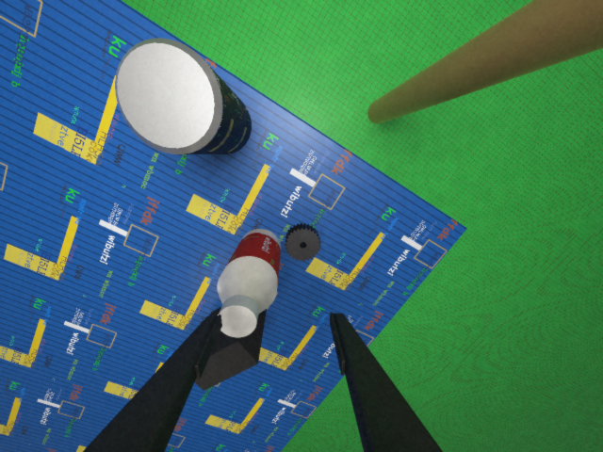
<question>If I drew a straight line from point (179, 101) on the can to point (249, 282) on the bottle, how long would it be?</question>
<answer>139 millimetres</answer>
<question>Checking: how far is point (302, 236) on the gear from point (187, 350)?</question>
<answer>186 millimetres</answer>
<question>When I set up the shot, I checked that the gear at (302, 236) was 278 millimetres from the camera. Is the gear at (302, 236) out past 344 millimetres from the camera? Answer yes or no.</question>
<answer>no</answer>
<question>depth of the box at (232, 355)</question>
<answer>238 millimetres</answer>
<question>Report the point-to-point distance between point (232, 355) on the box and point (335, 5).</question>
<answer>1089 millimetres</answer>
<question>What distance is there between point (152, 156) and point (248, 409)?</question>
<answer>438 millimetres</answer>
